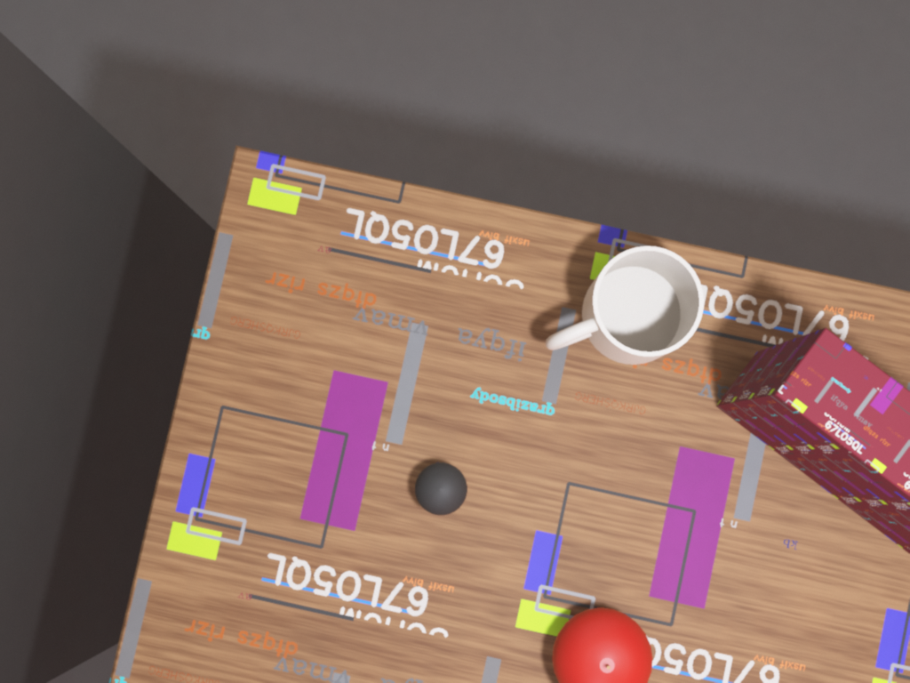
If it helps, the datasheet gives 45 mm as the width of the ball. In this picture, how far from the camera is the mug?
About 1264 mm.
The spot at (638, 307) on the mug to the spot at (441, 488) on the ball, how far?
About 245 mm.
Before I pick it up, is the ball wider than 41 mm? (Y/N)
Y.
